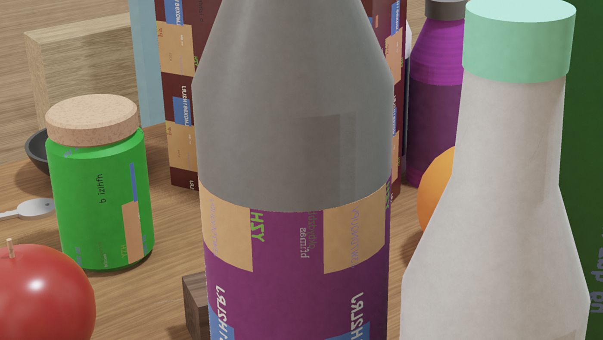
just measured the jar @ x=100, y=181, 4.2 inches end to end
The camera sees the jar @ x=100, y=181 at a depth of 19.4 inches.
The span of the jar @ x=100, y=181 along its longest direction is 4.2 inches.
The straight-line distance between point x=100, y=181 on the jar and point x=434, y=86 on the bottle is 9.1 inches.
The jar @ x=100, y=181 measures 2.2 inches across.
